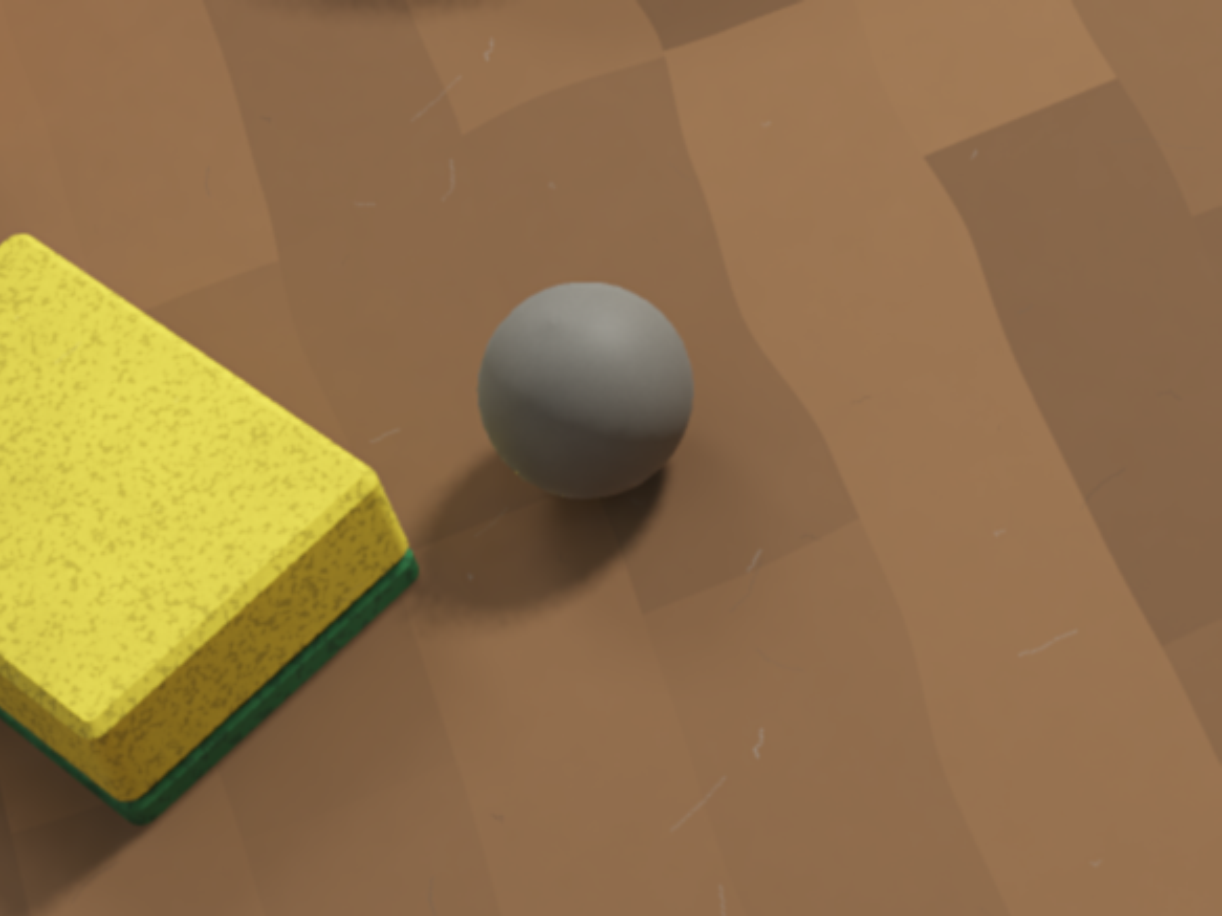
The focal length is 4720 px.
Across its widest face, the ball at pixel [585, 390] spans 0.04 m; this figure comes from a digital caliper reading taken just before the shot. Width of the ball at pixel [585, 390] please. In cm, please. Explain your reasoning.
Physical size = 4.0 cm (given)
No estimate is needed, so the answer is 4.0 cm.
